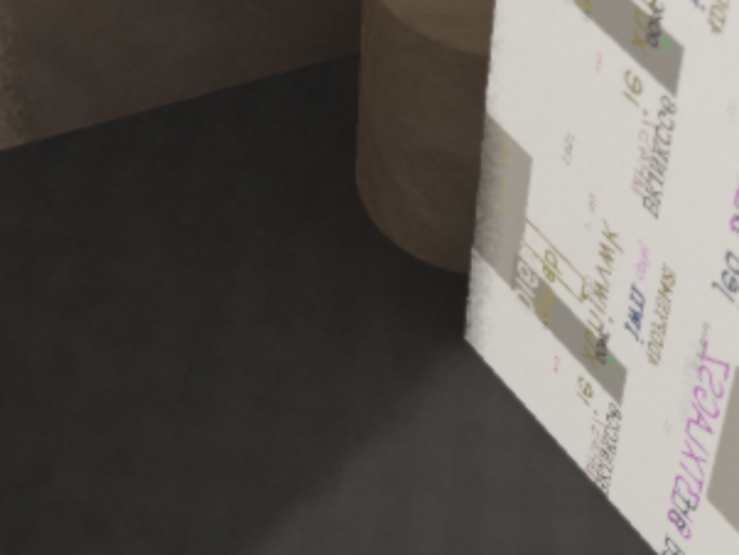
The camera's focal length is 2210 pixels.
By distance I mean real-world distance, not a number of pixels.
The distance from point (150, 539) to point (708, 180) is 9 centimetres.
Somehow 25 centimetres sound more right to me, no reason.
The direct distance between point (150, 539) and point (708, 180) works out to 9 centimetres.
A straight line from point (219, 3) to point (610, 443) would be 9 centimetres long.
